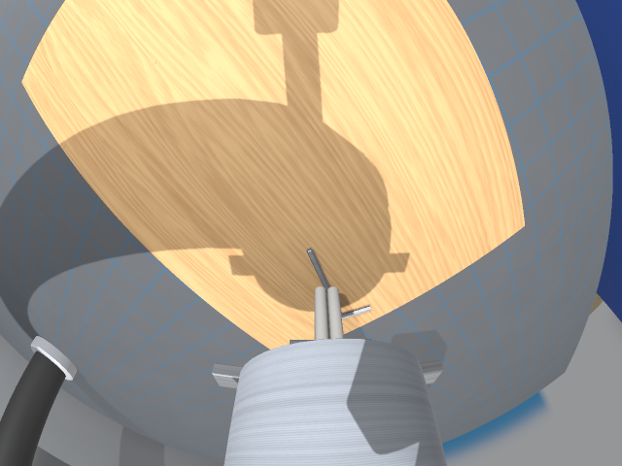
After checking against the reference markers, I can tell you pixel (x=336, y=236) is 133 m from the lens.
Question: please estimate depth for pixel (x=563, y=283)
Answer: 173 mm

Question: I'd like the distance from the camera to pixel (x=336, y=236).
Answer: About 133 mm, going by the photo. Is 133 m a typo?

